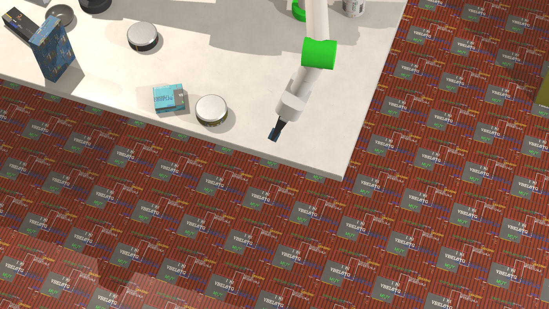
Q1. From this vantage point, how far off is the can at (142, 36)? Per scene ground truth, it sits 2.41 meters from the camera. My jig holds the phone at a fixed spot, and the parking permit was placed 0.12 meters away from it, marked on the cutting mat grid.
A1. According to the information above, 2.41 meters.

